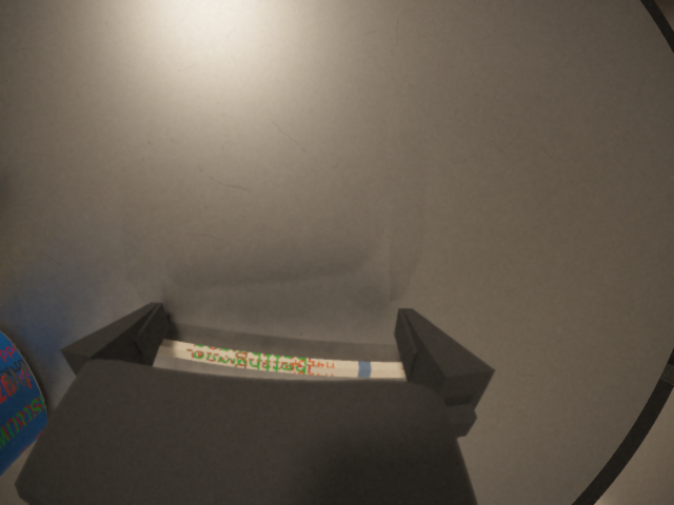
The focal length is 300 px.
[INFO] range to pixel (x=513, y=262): 12.5 cm.
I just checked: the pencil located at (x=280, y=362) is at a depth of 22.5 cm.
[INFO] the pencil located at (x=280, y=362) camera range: 22.5 cm.
